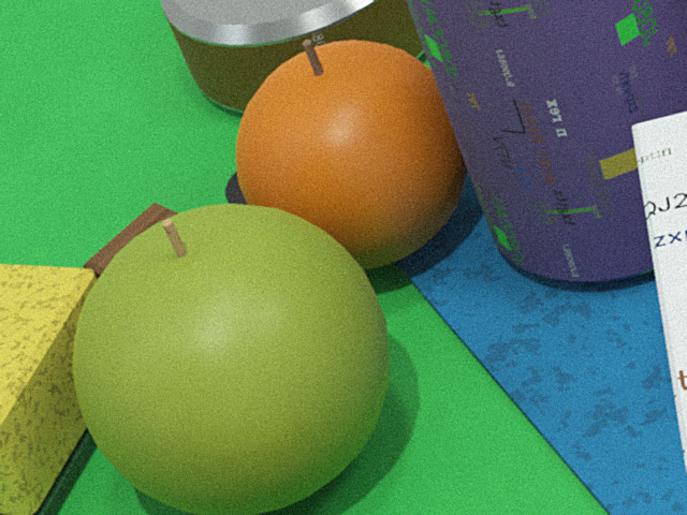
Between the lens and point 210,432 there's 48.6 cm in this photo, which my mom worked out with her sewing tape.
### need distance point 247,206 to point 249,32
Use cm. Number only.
10.6

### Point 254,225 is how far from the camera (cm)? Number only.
50.1

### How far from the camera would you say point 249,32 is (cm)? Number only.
60.7

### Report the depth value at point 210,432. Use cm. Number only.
48.6

